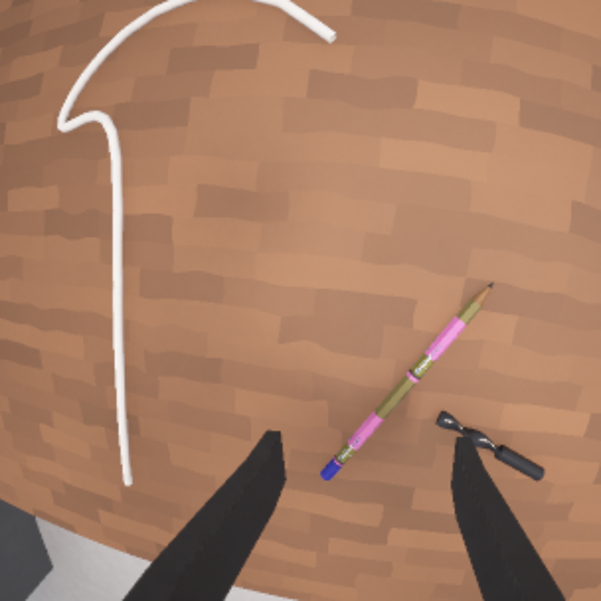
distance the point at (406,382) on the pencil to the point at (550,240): 0.101 m
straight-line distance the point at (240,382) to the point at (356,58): 0.179 m
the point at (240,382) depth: 0.241 m
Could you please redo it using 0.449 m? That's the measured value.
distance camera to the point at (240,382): 0.449 m
